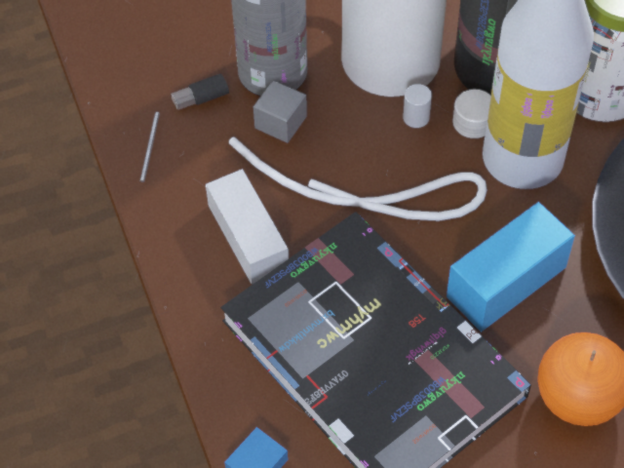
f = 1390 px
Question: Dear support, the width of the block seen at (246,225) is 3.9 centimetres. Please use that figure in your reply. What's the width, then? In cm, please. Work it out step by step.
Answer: Real size = 3.9 cm (from the question)
No estimate is needed, so the answer is 3.9 cm.
